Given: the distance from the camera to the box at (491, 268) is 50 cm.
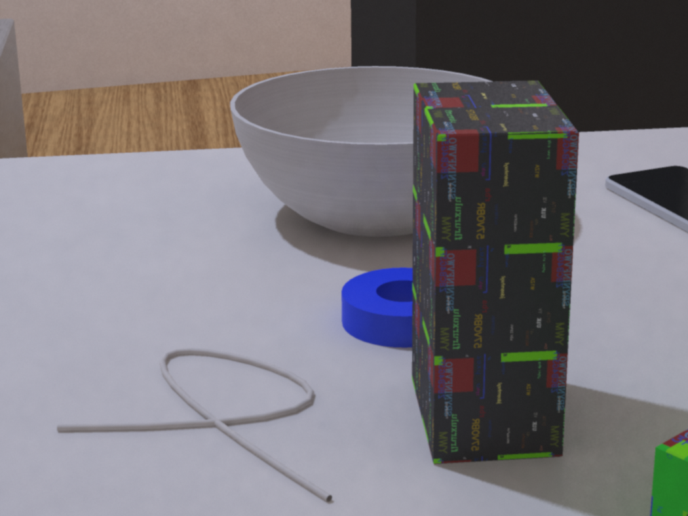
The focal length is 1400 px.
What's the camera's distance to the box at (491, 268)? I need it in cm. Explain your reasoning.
Distance ≈ 50.0 cm (as stated)
So the depth is 50.0 cm.
